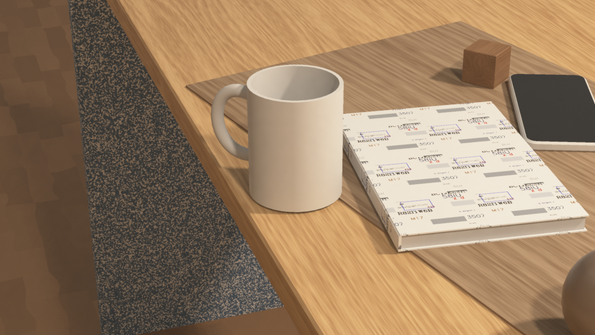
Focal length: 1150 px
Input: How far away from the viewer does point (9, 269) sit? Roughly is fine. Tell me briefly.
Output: About 210 cm from the camera.
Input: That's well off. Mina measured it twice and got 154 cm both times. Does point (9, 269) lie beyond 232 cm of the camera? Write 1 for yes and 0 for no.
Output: 0
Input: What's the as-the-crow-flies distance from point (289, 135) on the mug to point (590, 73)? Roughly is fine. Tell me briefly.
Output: Straight line: 29 cm.
